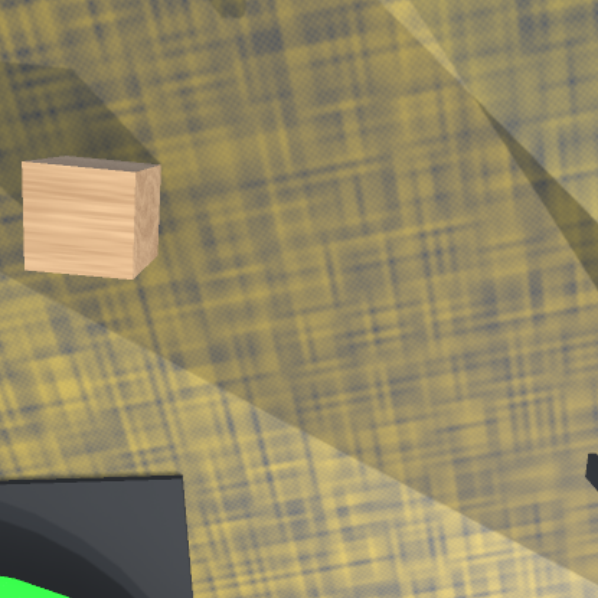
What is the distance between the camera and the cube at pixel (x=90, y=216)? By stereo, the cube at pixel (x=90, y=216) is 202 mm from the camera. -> 202 mm
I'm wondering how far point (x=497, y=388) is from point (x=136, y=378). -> 178 mm
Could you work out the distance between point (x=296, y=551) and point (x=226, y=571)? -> 39 mm
